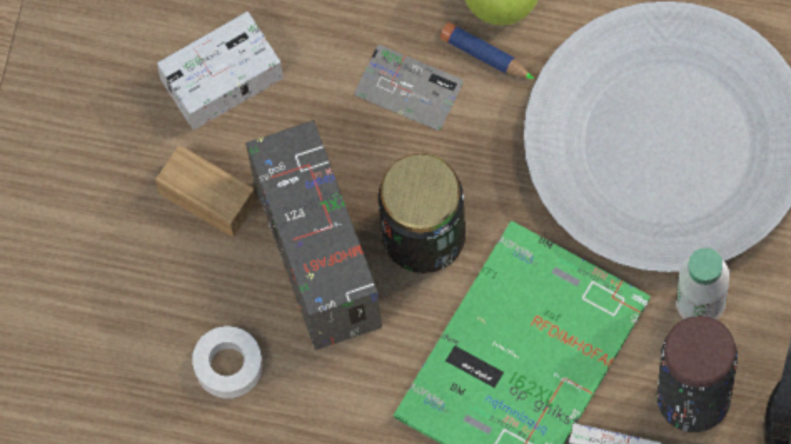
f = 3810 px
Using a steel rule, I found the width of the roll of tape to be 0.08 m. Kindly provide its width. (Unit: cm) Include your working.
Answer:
True size ≈ 8.0 cm (given)
Answer: 8.0 cm
